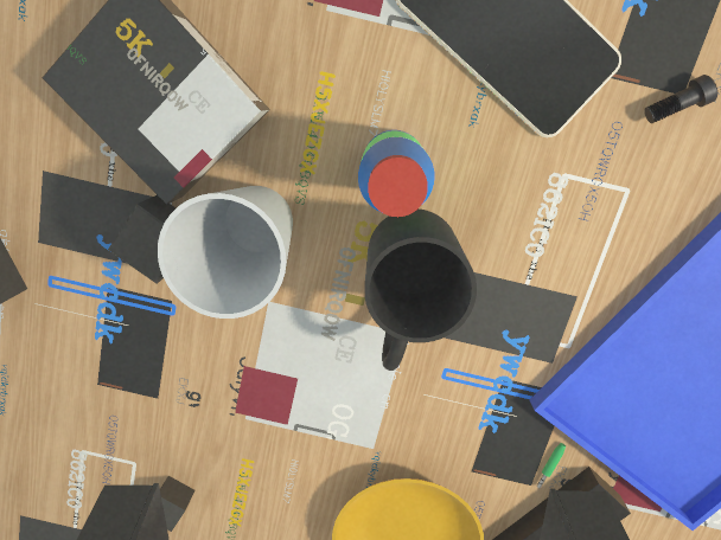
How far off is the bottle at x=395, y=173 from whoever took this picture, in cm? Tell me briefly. About 29.6cm.
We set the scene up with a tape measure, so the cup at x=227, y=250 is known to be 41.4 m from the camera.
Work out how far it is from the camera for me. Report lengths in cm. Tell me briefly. About 41.4cm, going by the photo. Is 41.4 m a typo?
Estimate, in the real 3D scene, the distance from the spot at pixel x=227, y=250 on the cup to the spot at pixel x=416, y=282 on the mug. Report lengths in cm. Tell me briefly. My estimate is 13.9cm.
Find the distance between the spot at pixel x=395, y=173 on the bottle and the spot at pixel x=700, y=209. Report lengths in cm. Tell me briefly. Roughly 24.9cm in a straight line.
